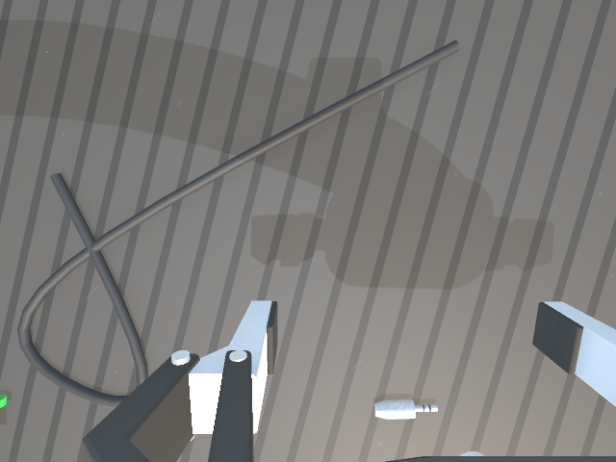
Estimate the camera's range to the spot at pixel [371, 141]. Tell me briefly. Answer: Seen from the camera, the spot at pixel [371, 141] lies at a depth of 20.4 cm.
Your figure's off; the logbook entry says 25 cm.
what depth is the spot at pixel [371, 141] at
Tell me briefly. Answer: Along the camera's viewing axis, the spot at pixel [371, 141] is 25 cm out.
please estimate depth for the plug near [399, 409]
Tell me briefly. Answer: The distance from the camera to the plug near [399, 409] is 24.5 cm.
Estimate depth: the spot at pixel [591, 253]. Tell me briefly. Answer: The camera is separated from the spot at pixel [591, 253] by 24.9 cm.
